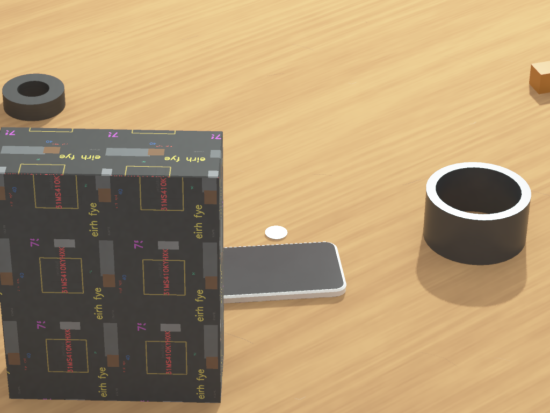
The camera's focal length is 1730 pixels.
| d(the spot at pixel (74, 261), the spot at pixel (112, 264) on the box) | 0.03m |
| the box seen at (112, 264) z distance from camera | 1.27m |
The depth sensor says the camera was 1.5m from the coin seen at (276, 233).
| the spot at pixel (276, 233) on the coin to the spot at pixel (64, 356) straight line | 0.28m |
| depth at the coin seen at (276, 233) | 1.5m |
